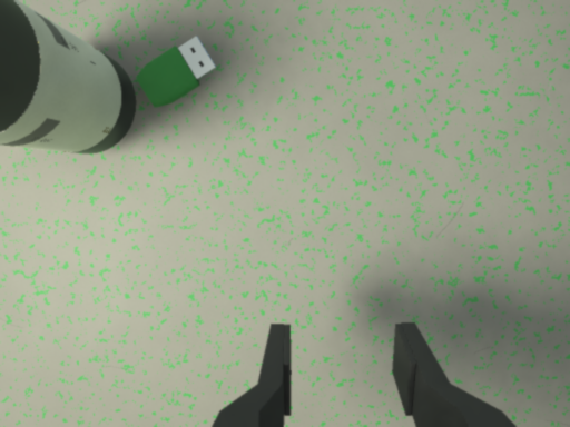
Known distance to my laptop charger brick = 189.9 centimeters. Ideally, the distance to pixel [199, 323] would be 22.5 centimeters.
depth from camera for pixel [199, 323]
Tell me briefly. Measured from the camera, pixel [199, 323] is 19.2 centimeters away.
